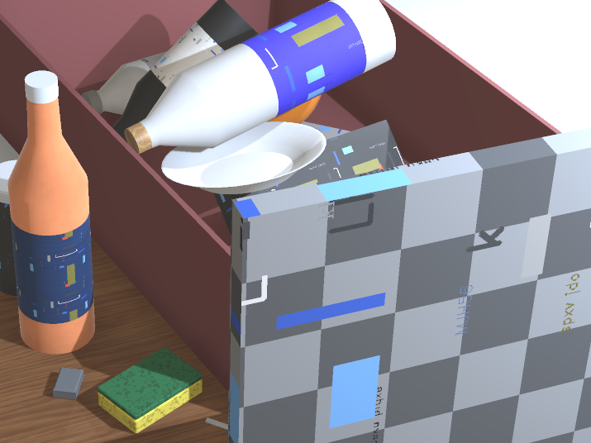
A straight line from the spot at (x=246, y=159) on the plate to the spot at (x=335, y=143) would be 4.2 inches long.
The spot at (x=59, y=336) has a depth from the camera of 65.8 inches.
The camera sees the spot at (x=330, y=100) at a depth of 81.6 inches.
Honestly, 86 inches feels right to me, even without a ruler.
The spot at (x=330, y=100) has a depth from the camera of 81.6 inches.
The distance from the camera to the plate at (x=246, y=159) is 70.7 inches.
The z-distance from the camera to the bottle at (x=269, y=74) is 69.8 inches.
